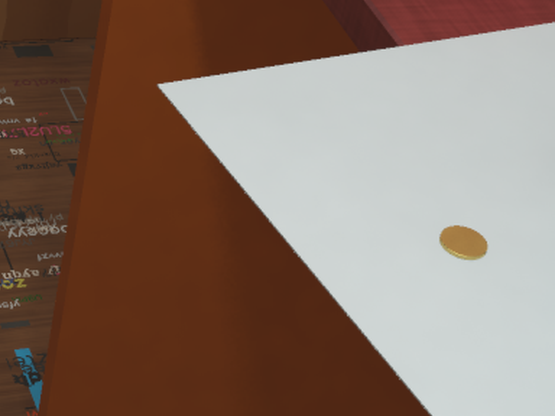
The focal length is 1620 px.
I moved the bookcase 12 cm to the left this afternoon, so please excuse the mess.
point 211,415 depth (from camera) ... 147.4 cm
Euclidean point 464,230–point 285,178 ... 7.8 cm
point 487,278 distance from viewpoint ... 65.7 cm
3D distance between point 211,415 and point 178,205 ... 26.3 cm
